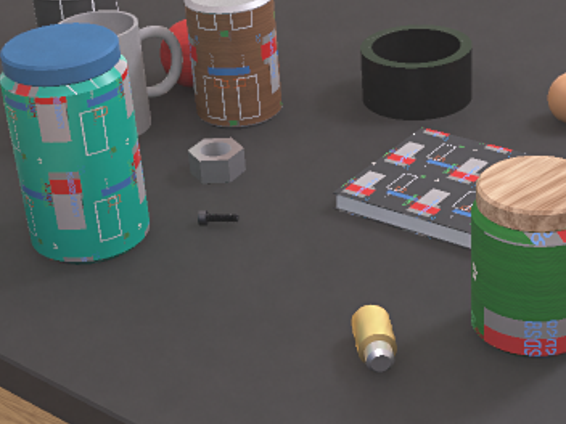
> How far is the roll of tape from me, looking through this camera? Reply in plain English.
Roughly 1.078 meters from the viewpoint.
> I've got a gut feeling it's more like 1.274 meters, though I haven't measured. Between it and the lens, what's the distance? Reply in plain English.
1.078 meters or so.
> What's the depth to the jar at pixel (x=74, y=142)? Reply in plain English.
That's 0.875 meters.
